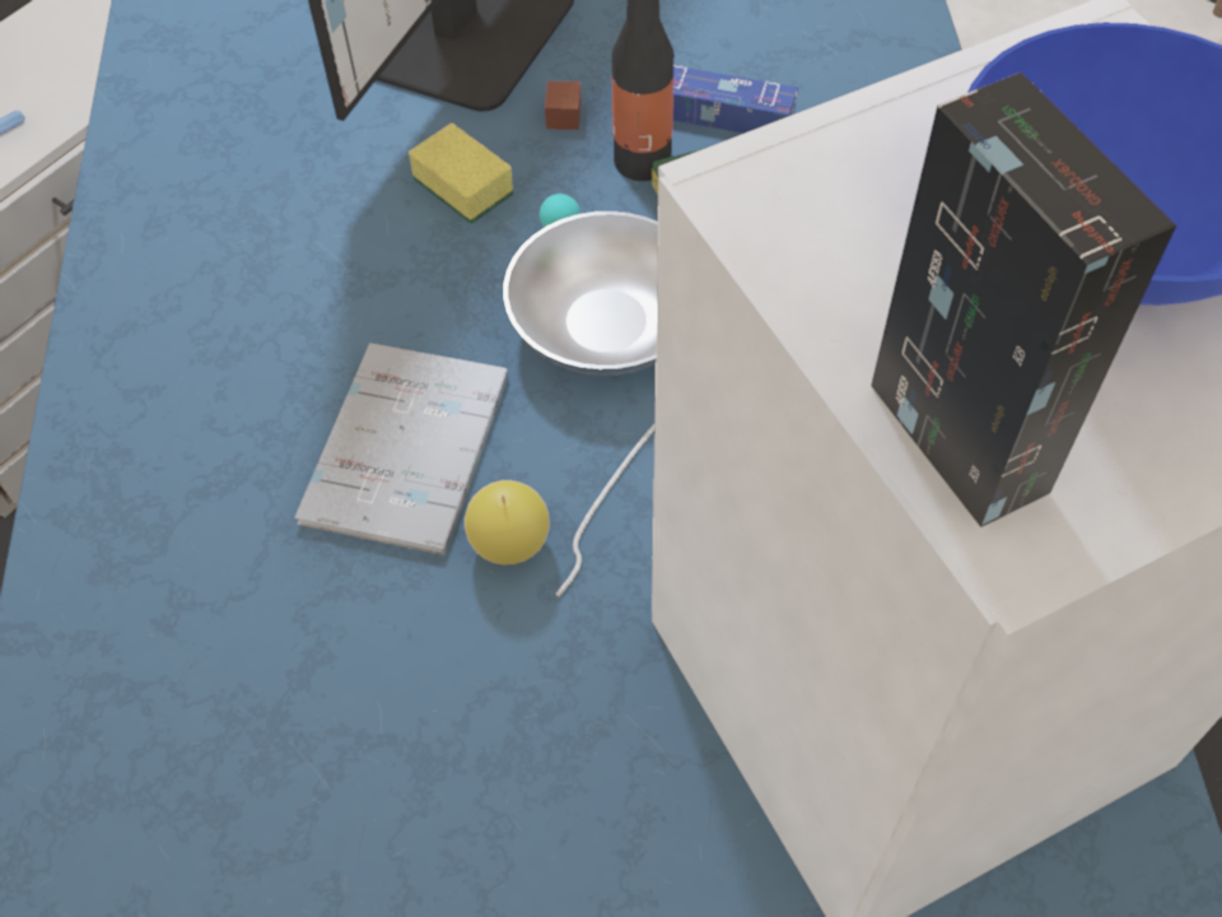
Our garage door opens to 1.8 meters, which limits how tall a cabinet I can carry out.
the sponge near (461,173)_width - 0.07 meters
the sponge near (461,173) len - 0.1 meters
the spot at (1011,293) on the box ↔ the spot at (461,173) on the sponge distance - 0.94 meters
